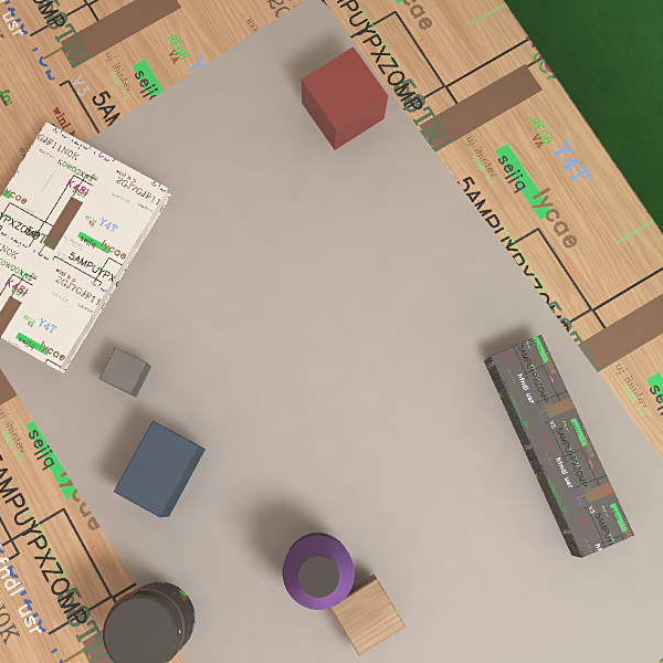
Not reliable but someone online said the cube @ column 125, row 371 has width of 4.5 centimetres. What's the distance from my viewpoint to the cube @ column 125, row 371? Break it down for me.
True size: about 3.6 cm
Edge pixels: (107, 362), (143, 381)
Apparent size = sqrt((143 - 107)^2 + (381 - 362)^2) = 41 px
Focal length: about 1030 px
Distance from the camera = focal length * true size / apparent size = 1030 * 3.6 / 41 = 90.4 cm
